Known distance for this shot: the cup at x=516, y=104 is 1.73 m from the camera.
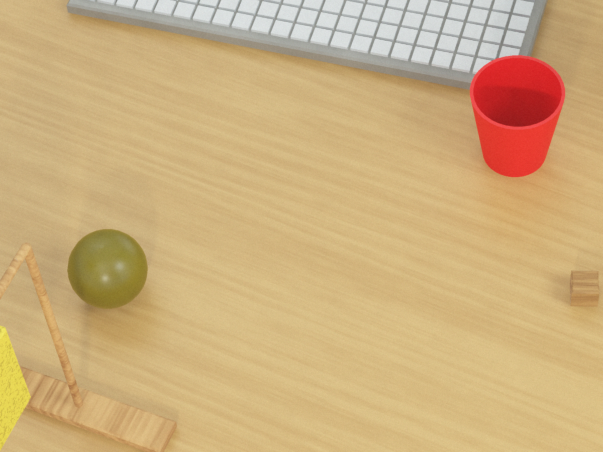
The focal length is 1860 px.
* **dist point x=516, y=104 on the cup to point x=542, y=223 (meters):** 0.12
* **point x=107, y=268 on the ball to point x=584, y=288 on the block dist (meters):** 0.42
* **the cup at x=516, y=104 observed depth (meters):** 1.73
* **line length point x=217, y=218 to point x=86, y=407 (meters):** 0.23
